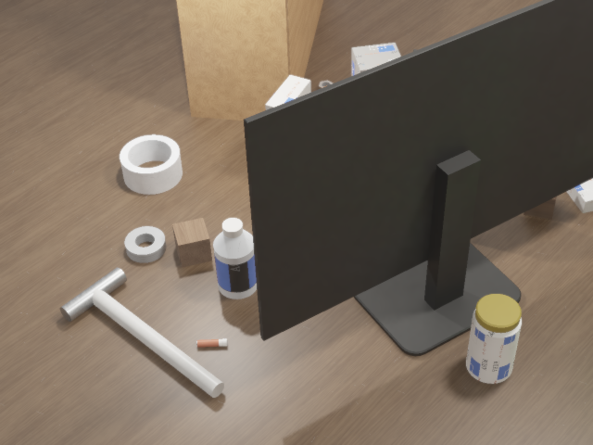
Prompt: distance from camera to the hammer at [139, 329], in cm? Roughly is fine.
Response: 148

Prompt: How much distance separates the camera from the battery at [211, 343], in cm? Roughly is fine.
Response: 148

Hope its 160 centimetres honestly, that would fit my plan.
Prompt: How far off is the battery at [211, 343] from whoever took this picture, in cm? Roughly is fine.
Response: 148

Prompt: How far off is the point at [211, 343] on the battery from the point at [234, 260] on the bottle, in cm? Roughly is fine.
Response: 13

